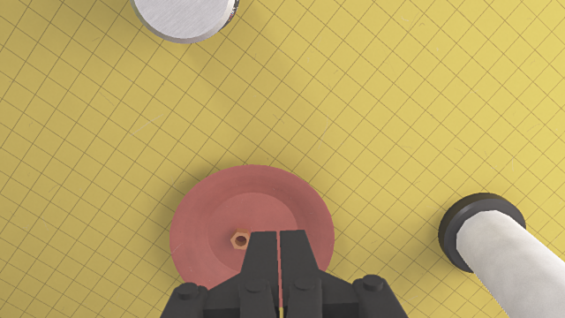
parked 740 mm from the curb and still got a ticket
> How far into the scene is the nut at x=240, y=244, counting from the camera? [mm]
491 mm
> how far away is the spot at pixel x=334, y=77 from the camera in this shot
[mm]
450 mm
